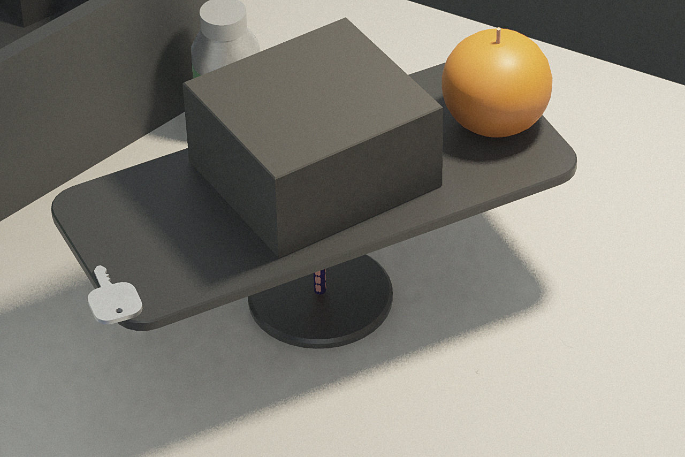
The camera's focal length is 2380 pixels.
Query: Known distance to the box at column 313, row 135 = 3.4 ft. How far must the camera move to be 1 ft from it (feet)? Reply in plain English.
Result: That would be 2.4 ft.
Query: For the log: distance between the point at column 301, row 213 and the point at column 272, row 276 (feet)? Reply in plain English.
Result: The vector from the point at column 301, row 213 to the point at column 272, row 276 has a length of 0.1 ft.
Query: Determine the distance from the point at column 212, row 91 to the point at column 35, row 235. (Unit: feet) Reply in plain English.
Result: From the point at column 212, row 91 to the point at column 35, row 235 it is 0.5 ft.
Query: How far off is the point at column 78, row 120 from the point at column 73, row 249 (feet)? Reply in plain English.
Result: Between the point at column 73, row 249 and the point at column 78, row 120, the distance is 0.5 ft.
